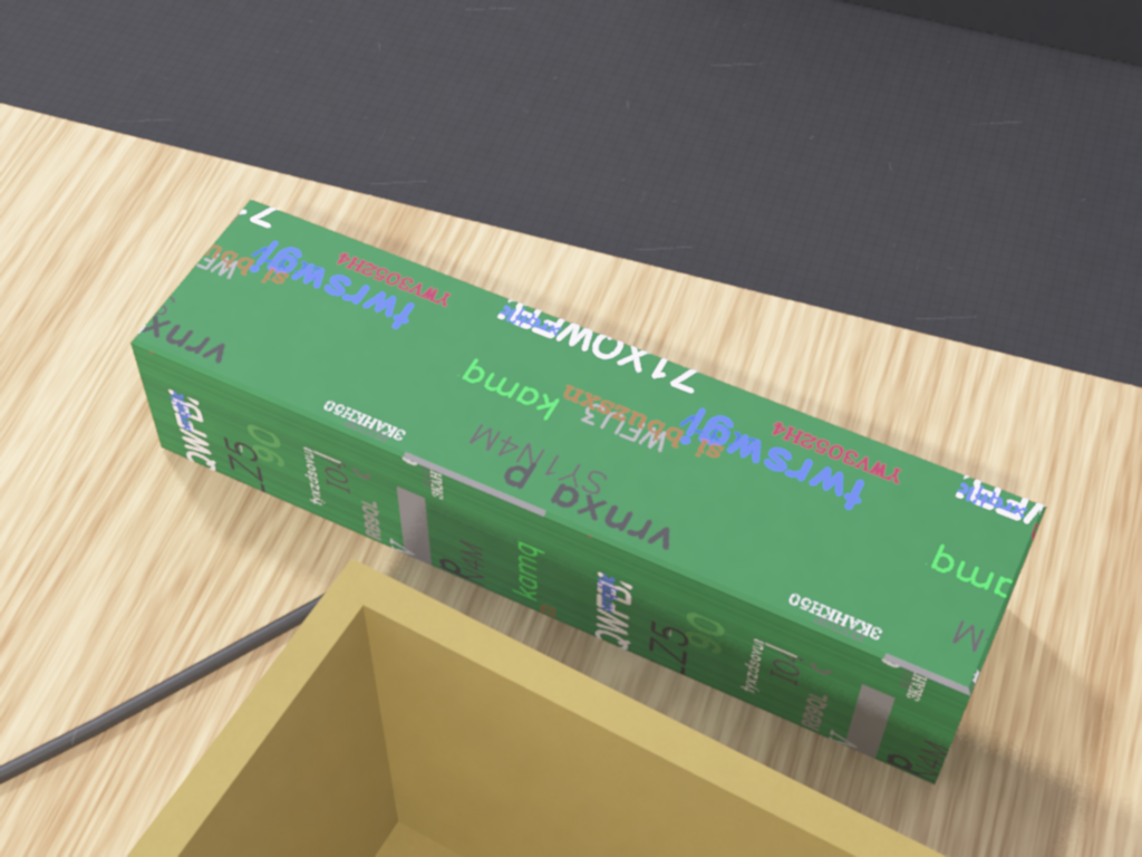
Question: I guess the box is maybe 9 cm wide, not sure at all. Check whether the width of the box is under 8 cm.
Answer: Yes

